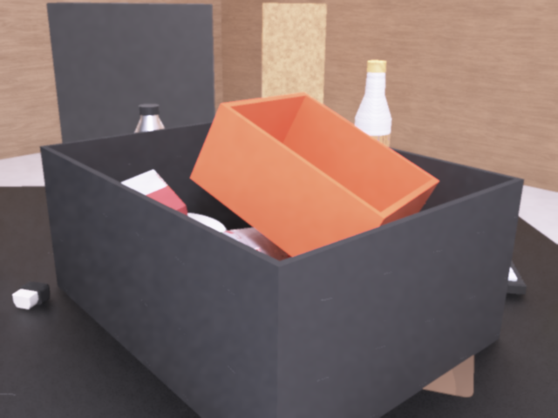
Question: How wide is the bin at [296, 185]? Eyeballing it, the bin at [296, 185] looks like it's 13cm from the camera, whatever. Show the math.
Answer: Distance ≈ 46.2 cm
Edges: (214, 119), (377, 226)
Apparent span = √((377 - 214)² + (226 - 119)²) = 195 px
Focal length ≈ 590 px
True span = distance × apparent span / focal length = 46.2 × 195 / 590 = 15.3 cm
